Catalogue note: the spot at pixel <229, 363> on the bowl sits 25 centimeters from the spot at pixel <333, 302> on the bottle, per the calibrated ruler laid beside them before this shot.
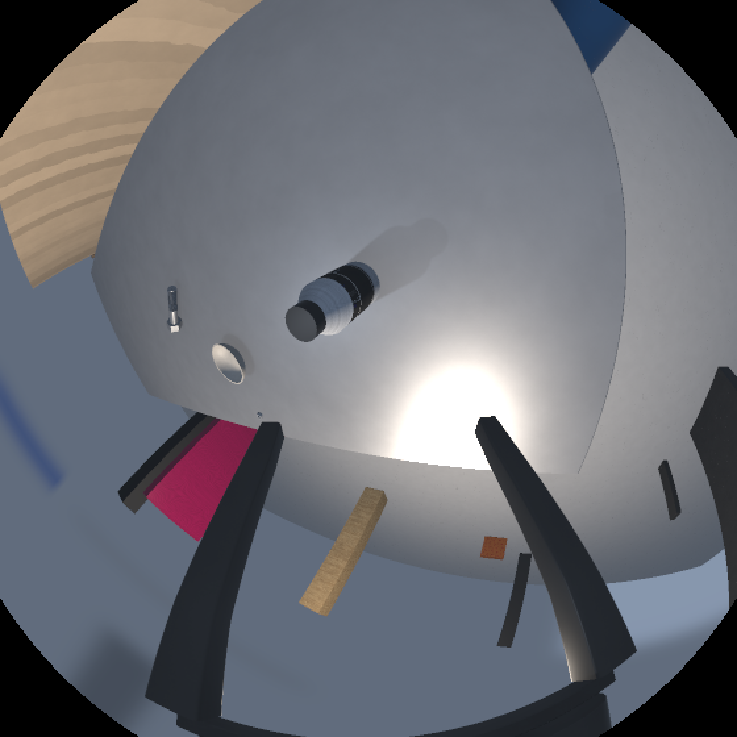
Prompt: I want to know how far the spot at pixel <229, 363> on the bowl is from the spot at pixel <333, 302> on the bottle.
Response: 25 centimeters.

